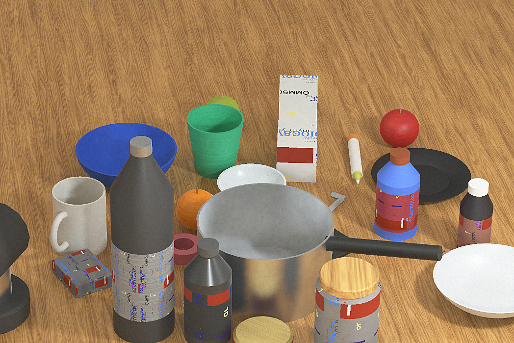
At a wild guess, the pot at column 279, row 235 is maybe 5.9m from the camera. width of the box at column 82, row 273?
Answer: About 0.07m.
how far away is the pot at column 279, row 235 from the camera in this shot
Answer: About 3.07m.
